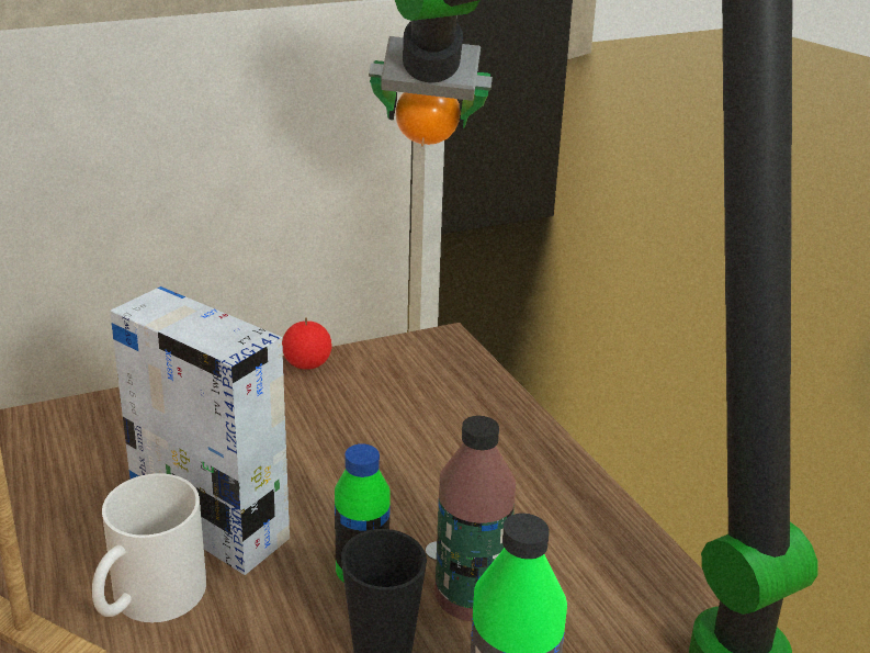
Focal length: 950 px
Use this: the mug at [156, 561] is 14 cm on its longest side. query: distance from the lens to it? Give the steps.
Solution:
True size ~ 14.0 cm (given)
Edges: (149, 474), (149, 621)
Apparent size = 621 - 474 = 147 px
Distance from the camera = focal length * true size / apparent size = 950 * 14.0 / 147 = 90.5 cm
